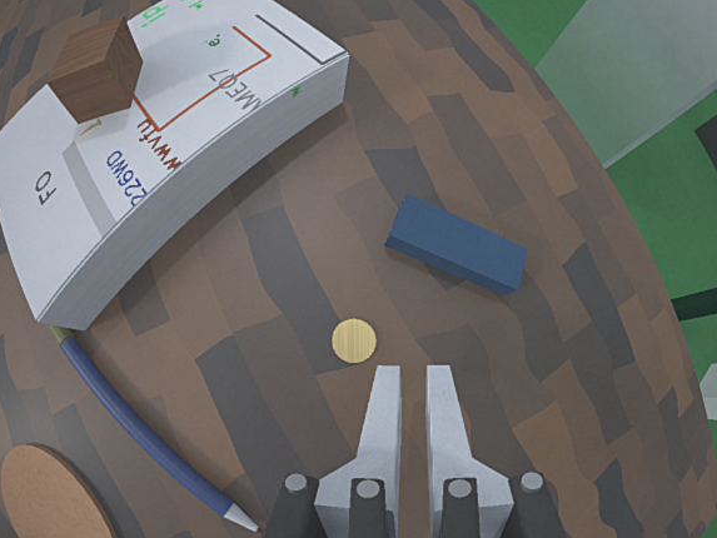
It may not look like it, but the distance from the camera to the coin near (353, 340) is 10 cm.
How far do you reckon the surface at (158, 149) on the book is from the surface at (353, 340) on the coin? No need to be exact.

I get 8 cm.

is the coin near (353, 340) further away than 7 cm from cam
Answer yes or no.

yes

